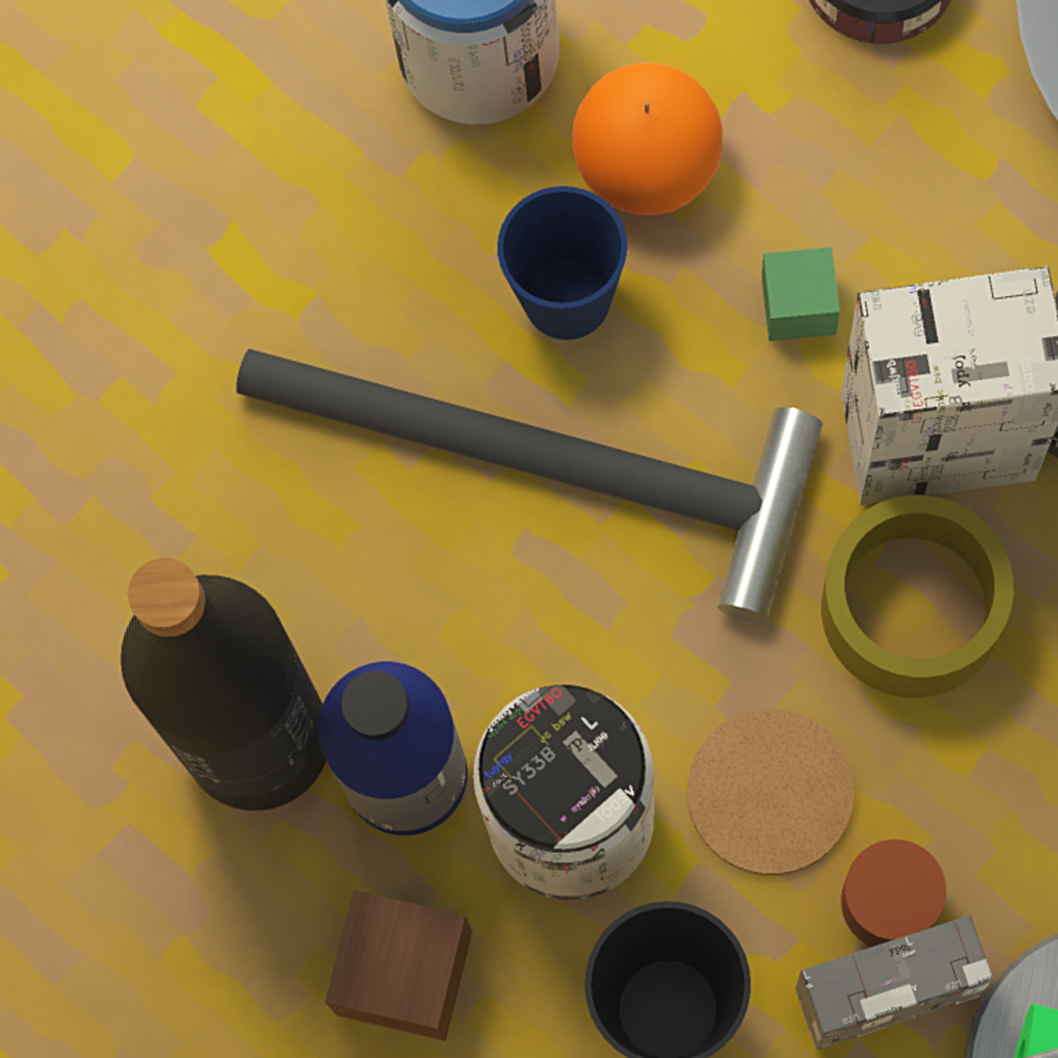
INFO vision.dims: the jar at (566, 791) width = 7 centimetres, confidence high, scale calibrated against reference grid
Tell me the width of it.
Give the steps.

Actual size = 7.0 cm (as stated)
There's nothing to calculate: the width is 7.0 cm.
